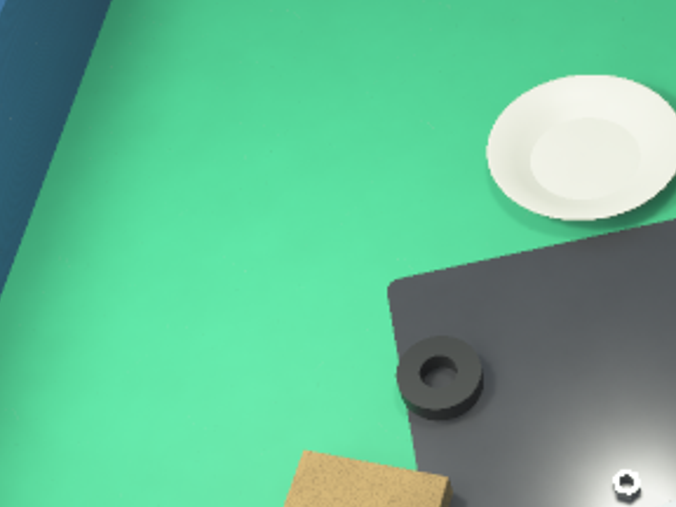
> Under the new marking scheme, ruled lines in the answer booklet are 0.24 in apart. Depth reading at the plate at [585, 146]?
48.2 in
